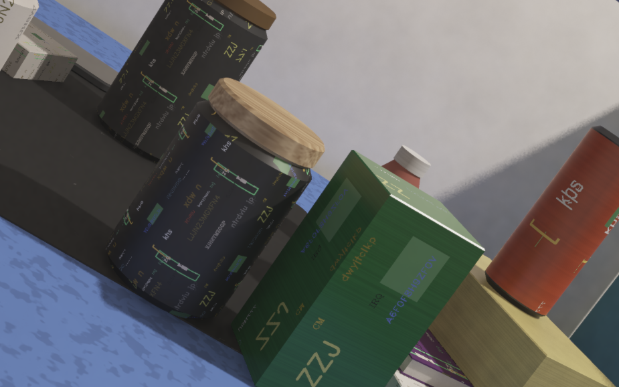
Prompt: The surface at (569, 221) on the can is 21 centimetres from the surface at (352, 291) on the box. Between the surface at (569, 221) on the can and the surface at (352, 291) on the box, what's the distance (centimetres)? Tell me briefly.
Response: 21 centimetres, going by the figure you gave.

